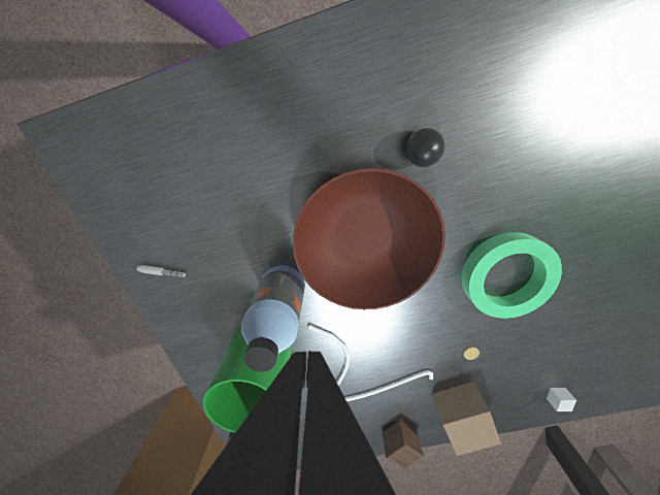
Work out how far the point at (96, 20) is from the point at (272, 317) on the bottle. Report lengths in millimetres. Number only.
1401

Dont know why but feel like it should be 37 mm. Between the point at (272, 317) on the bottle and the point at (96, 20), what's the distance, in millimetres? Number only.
1401

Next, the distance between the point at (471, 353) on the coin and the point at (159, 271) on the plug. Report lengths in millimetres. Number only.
457

